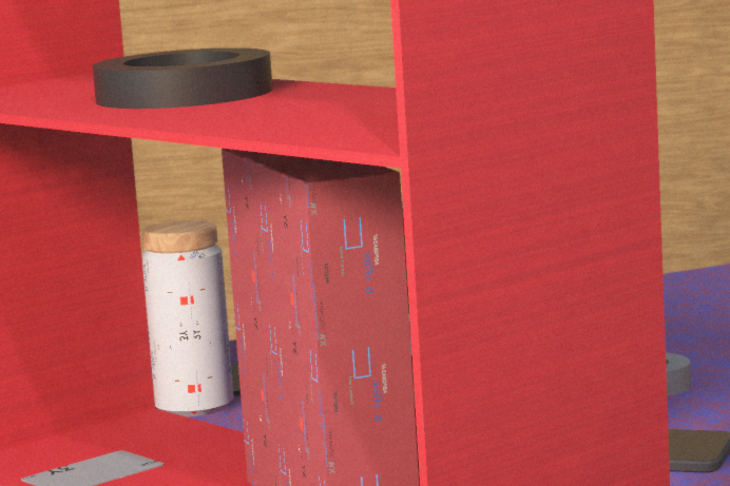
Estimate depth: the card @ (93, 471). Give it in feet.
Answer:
About 5 ft
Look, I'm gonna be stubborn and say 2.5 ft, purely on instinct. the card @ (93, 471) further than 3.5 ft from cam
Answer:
Yes
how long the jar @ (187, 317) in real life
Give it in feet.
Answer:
About 0.5 ft
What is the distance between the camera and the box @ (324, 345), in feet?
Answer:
About 4.2 ft
